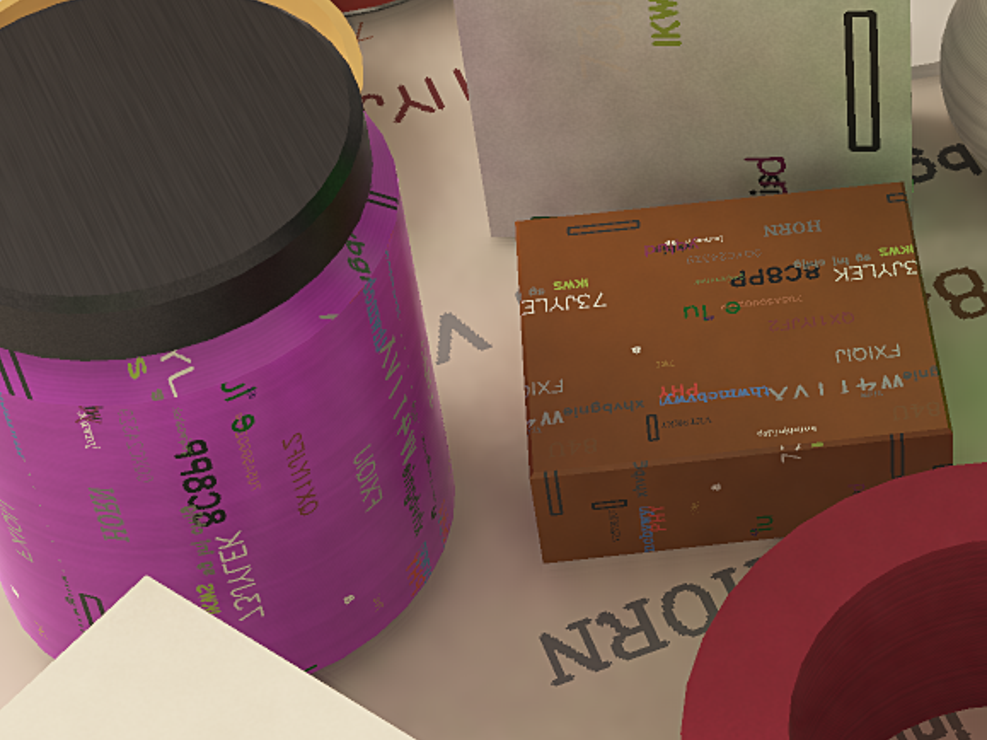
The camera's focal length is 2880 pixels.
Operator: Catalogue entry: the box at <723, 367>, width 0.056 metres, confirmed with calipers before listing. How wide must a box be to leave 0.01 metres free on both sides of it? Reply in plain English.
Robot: That would be 0.076 metres.
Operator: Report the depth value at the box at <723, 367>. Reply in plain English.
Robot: Depth: 0.394 metres.
